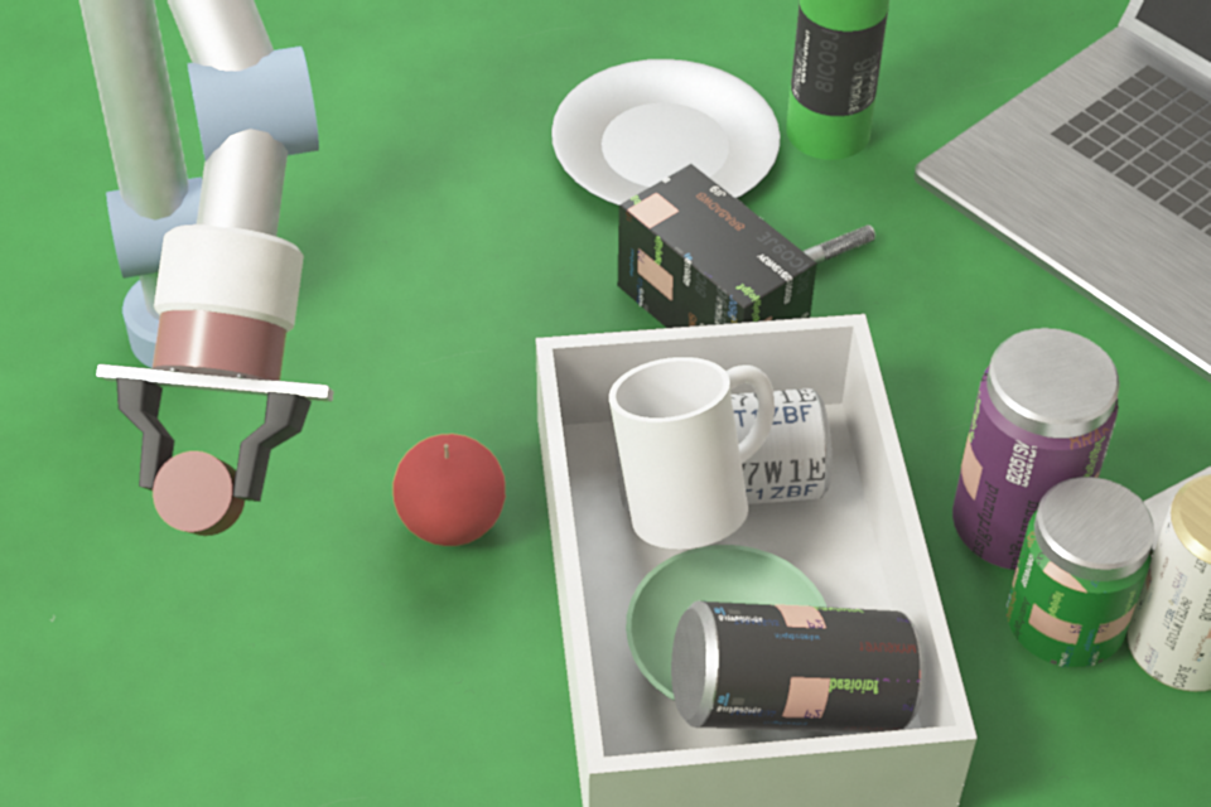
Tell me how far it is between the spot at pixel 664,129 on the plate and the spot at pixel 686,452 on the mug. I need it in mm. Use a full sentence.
The segment joining the spot at pixel 664,129 on the plate and the spot at pixel 686,452 on the mug has a length of 418 mm.
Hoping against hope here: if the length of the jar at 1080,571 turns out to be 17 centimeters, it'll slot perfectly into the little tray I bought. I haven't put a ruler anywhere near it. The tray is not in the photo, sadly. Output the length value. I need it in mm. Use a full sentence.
The span of the jar at 1080,571 along its longest direction is 110 mm.
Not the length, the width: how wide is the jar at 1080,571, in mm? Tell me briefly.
The true width of the jar at 1080,571 is 66 mm.
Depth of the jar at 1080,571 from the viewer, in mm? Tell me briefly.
The scene depth at the jar at 1080,571 is 1115 mm.
